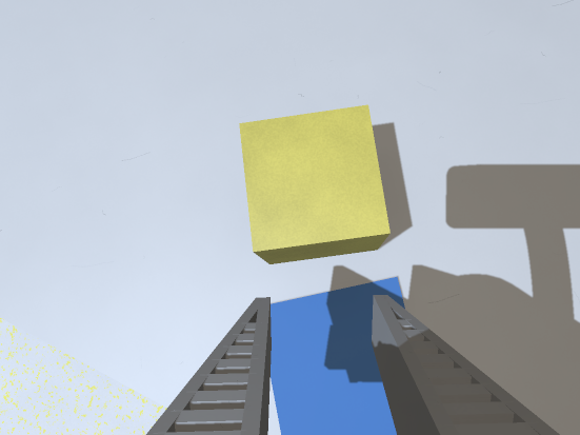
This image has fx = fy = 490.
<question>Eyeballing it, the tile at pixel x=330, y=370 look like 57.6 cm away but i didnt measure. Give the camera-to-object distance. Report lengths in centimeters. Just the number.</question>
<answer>21</answer>
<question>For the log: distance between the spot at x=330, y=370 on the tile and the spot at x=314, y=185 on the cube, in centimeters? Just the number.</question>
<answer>8.4</answer>
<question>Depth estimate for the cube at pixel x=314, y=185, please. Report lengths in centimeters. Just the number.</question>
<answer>17.7</answer>
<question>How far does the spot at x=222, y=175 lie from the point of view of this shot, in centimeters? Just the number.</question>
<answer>23.3</answer>
